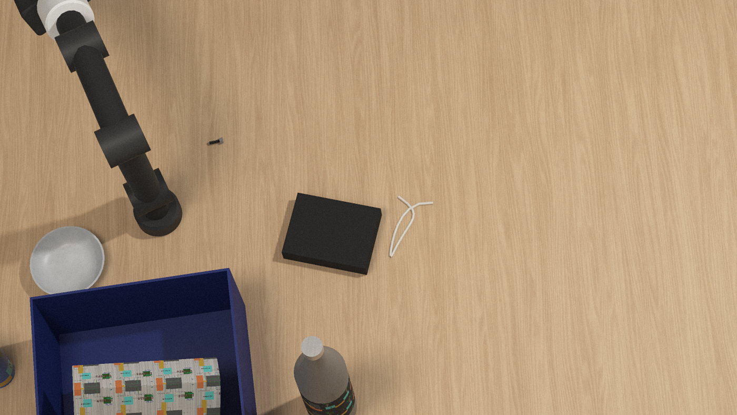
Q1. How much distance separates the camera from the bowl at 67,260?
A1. ~2.8 metres

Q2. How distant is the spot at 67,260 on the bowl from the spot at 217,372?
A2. ~0.4 metres

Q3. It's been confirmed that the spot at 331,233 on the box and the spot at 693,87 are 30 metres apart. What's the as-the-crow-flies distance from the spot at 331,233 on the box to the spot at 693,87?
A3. I think there's been a mix-up: it looks like 0.63 metres, not 30 metres.

